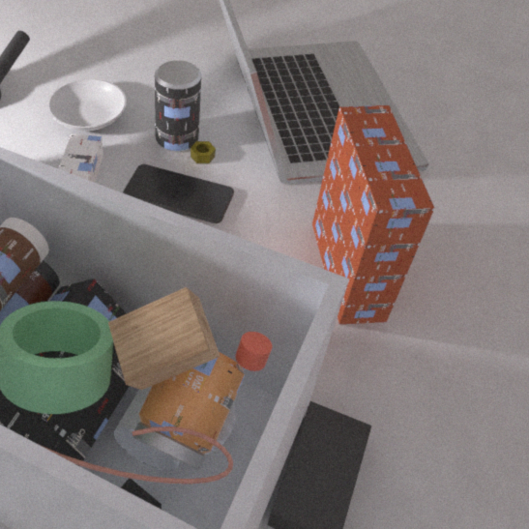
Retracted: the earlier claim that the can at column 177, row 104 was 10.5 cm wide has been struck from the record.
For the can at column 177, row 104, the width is 6.3 cm.
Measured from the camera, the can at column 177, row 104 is 95.6 cm away.
